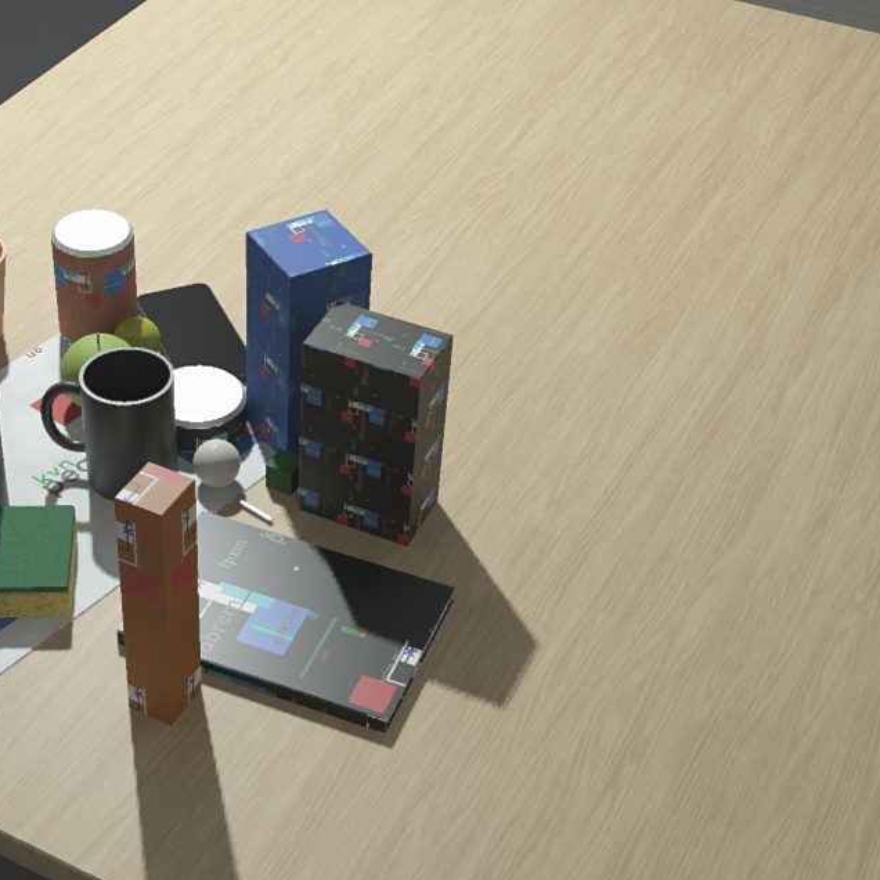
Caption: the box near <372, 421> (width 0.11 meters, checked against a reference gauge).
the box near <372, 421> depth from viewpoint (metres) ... 1.28
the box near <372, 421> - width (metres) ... 0.11
